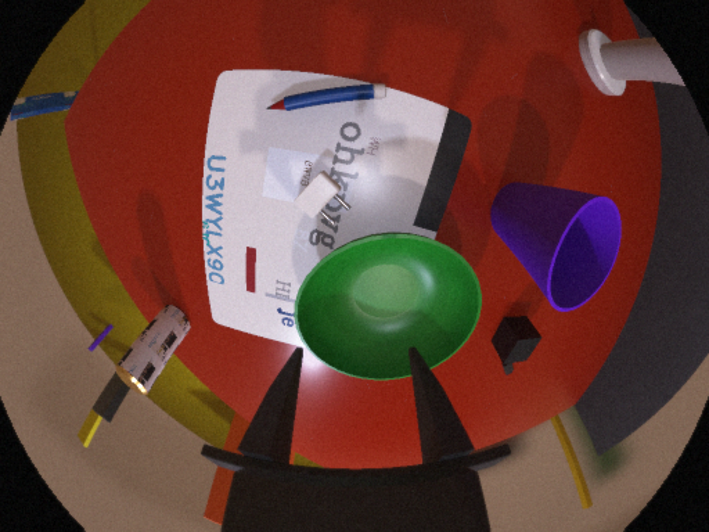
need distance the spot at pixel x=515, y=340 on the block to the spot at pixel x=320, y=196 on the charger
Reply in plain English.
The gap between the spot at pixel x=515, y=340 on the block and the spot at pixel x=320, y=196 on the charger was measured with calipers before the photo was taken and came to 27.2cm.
Using the given value, 27.2cm.

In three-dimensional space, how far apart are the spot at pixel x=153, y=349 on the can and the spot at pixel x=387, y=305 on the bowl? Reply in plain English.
Straight line: 29.3cm.

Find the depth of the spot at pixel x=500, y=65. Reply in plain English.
12.9cm from the camera.

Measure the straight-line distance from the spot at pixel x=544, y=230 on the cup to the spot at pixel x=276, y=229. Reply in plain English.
Straight line: 22.1cm.

